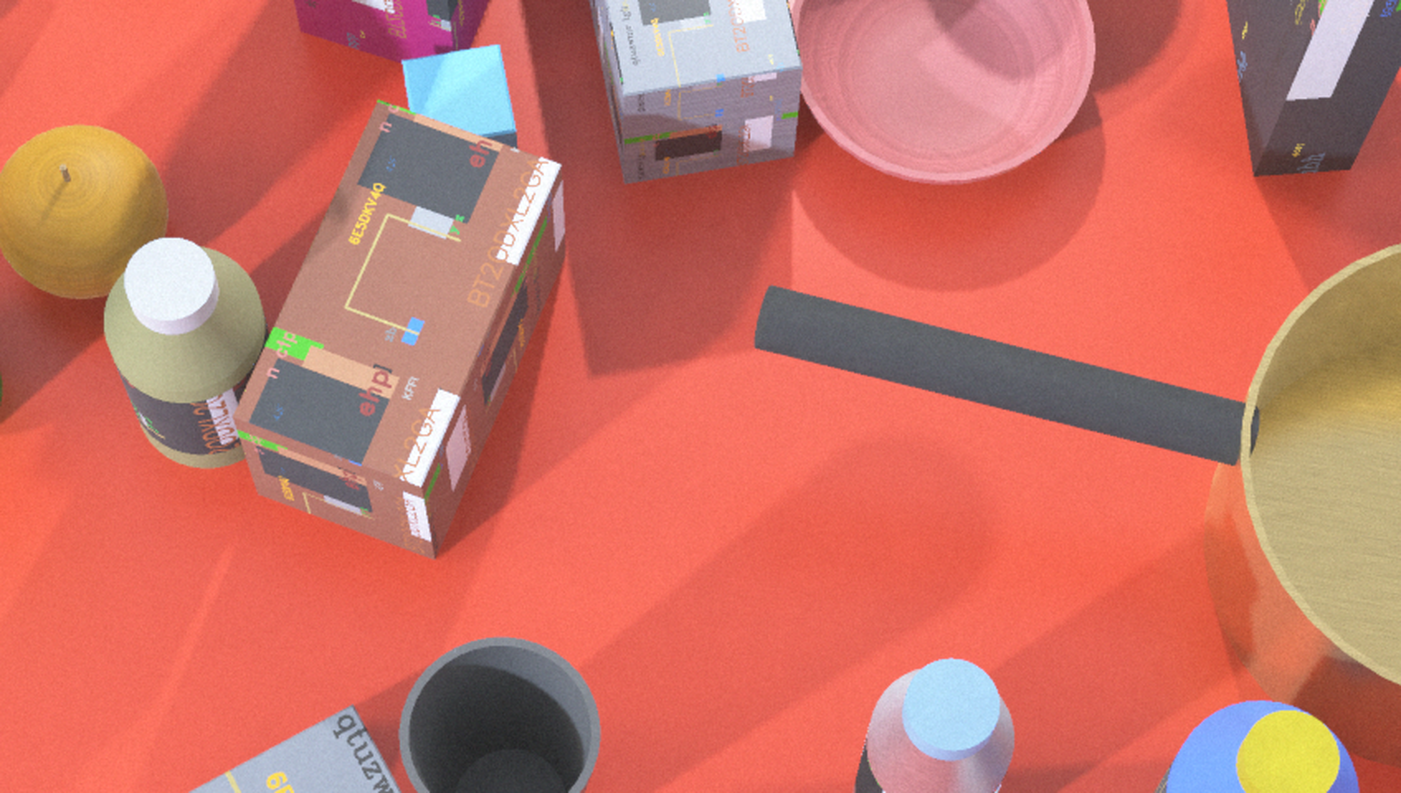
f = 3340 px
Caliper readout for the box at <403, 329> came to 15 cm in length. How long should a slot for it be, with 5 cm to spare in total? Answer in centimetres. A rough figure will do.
20 cm
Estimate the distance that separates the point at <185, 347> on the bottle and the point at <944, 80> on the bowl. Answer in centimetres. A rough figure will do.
about 32 cm
